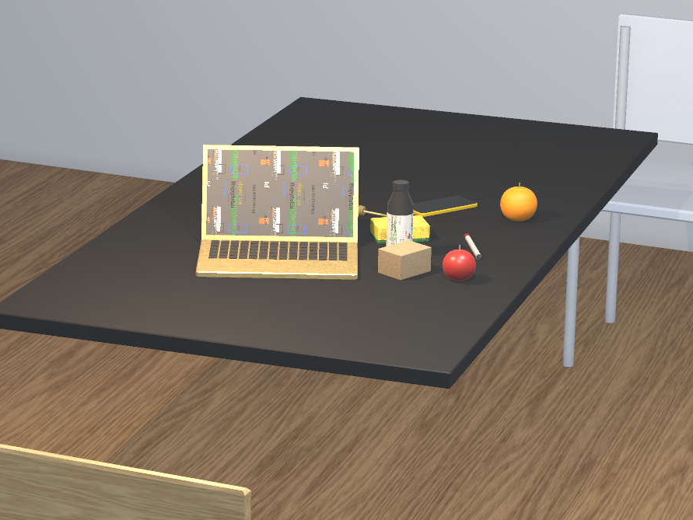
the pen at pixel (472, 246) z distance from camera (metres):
4.99
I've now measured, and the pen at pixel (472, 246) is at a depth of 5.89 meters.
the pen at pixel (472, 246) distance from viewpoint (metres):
5.89
